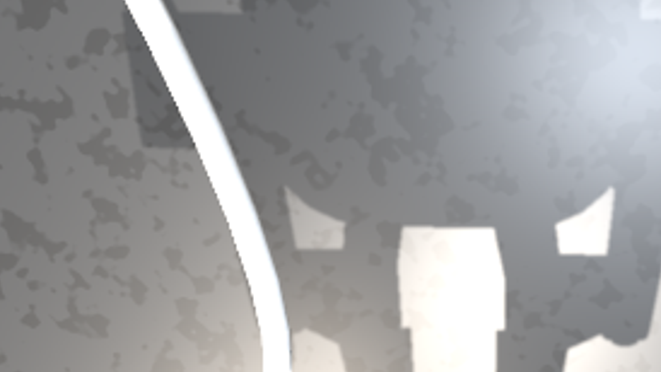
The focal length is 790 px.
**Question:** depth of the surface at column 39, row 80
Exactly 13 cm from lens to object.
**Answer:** 13 cm

